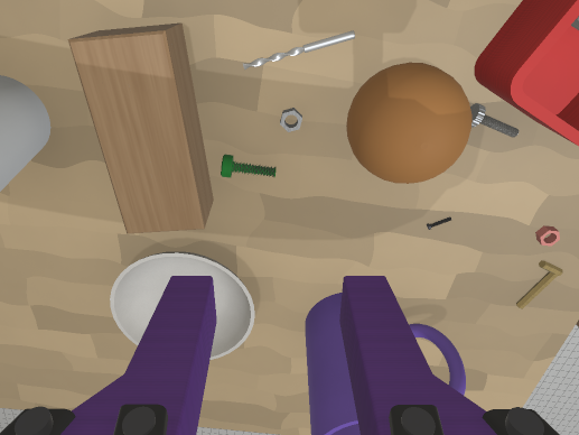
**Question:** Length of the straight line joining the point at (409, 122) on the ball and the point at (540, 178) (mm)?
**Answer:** 145

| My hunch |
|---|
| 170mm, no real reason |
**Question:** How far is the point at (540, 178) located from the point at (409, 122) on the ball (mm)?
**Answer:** 145

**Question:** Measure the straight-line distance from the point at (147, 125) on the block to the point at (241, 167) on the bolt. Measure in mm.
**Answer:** 69

